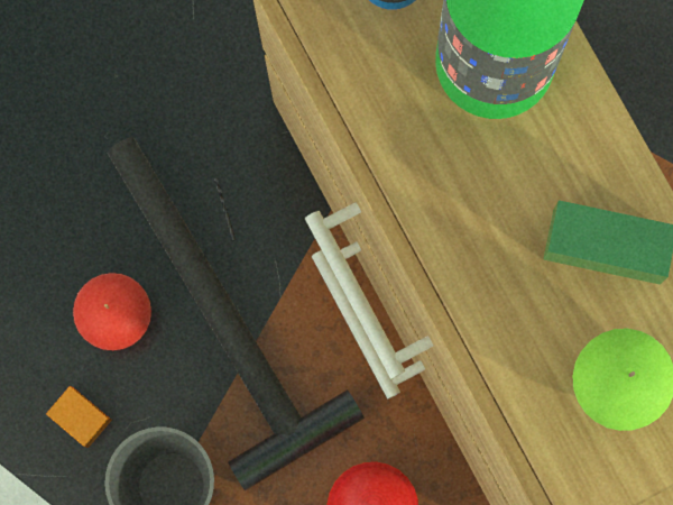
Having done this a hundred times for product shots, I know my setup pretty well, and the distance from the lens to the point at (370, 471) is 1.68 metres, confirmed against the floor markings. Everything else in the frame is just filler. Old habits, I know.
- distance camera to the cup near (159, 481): 1.74 metres
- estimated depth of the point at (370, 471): 1.68 metres
